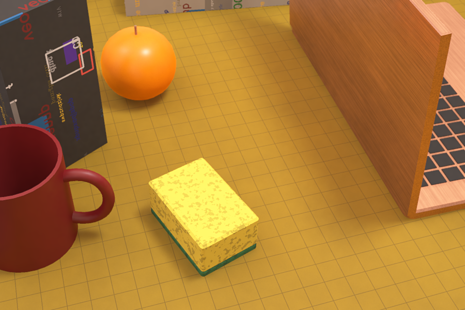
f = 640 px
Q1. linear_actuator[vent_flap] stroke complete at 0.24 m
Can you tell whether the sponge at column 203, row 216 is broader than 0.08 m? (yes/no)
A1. no

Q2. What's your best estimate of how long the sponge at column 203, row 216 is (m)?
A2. 0.09 m

